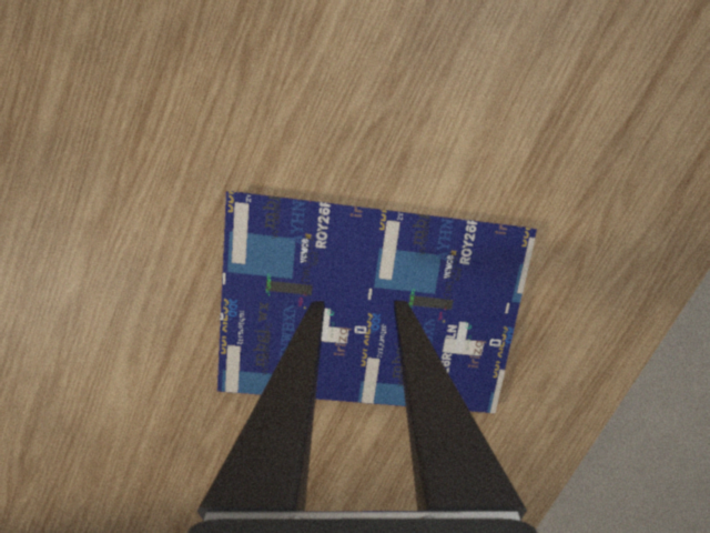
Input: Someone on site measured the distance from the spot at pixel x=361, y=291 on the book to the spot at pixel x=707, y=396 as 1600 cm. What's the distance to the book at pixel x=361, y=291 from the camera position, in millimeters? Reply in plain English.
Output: The depth is 241 mm.
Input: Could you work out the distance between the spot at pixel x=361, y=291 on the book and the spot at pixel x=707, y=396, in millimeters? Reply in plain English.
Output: It looks closer to 1609 mm, so I'd double-check that 1600 cm.
